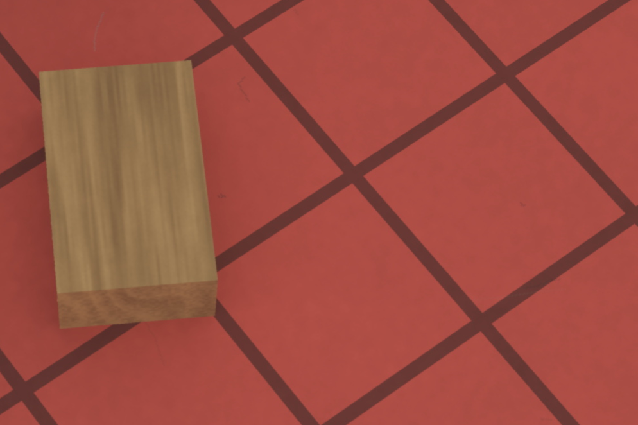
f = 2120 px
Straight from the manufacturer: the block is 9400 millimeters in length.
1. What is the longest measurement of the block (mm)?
That 9400 millimeters doesn't fit this picture. I'd estimate 64 millimeters.
